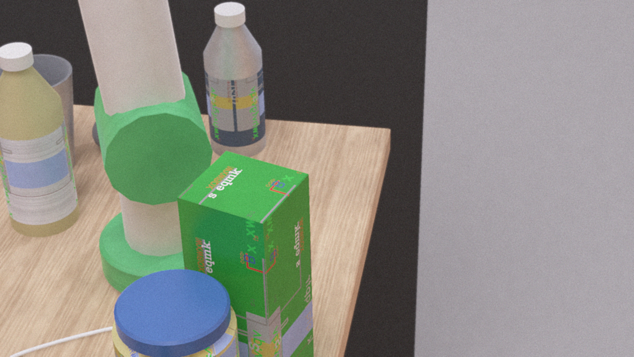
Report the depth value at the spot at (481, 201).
The camera is 104.6 in from the spot at (481, 201).
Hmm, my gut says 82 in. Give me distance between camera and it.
104.6 in or so.
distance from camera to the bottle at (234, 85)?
Roughly 46.5 in.
